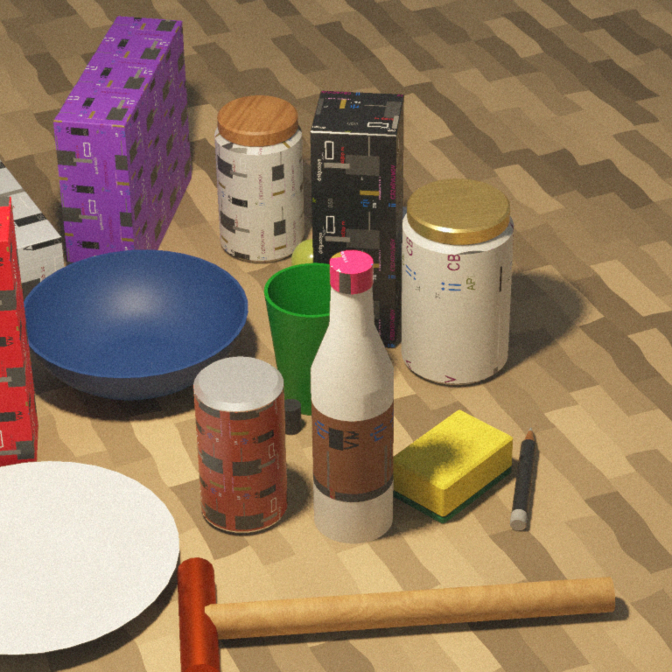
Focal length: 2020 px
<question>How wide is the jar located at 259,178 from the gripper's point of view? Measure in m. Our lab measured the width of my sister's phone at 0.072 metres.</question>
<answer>about 0.08 metres</answer>
